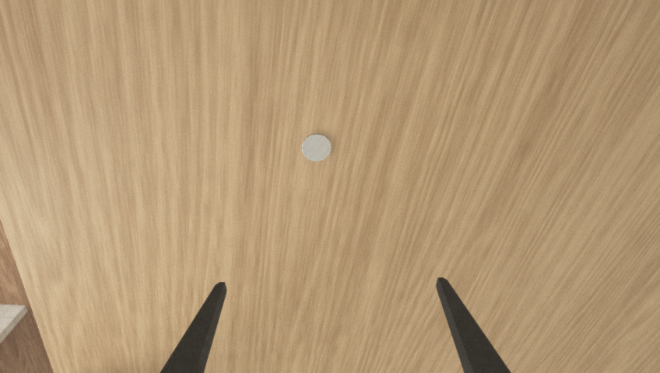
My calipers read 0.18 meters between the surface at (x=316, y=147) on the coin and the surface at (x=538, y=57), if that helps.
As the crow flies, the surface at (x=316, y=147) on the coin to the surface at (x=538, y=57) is 0.18 meters.
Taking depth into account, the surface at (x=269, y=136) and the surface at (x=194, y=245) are 0.13 meters apart.
